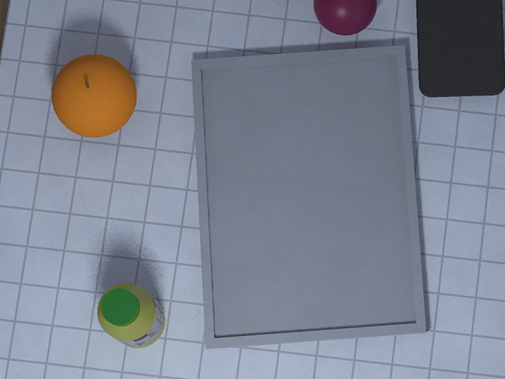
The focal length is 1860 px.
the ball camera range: 1.6 m
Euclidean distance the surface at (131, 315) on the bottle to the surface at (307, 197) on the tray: 0.2 m
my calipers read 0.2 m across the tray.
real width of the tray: 0.2 m
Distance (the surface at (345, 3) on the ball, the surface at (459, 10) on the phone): 0.1 m
